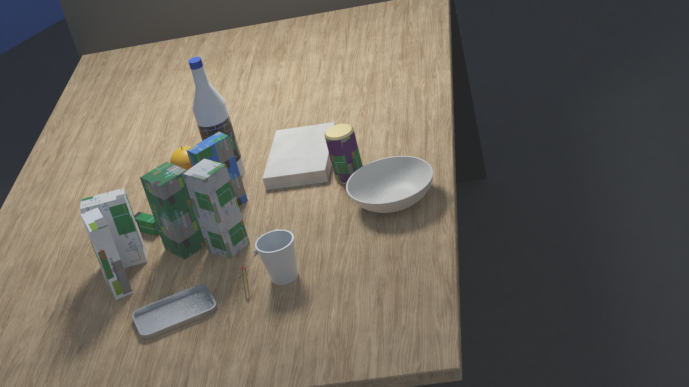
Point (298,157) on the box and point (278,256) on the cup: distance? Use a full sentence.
The segment joining point (298,157) on the box and point (278,256) on the cup has a length of 0.46 m.
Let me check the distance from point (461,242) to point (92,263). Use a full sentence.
Going straight from point (461,242) to point (92,263) covers 1.27 m.
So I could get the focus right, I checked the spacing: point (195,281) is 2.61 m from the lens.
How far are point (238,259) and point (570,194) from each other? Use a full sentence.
Point (238,259) and point (570,194) are 1.44 m apart.
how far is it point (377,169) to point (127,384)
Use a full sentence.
Measured in 3D, the distance from point (377,169) to point (127,384) is 0.75 m.
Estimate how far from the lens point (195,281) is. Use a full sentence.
Along the camera's viewing axis, point (195,281) is 2.61 m out.
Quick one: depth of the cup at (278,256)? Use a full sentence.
The camera is separated from the cup at (278,256) by 2.49 m.
